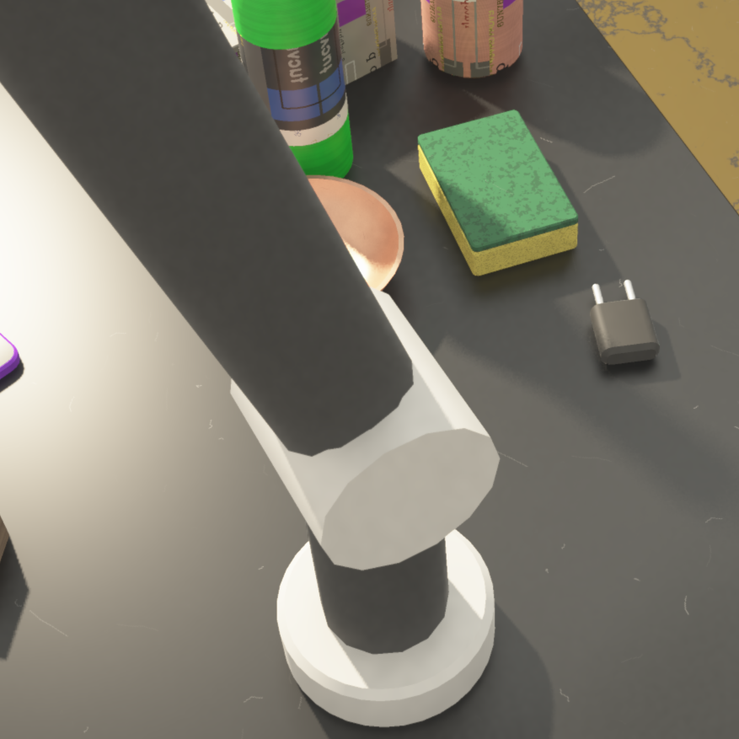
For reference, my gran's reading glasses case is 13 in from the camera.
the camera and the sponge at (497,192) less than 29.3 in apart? No.
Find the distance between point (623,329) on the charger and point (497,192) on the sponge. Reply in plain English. Somewhere around 4.8 in.
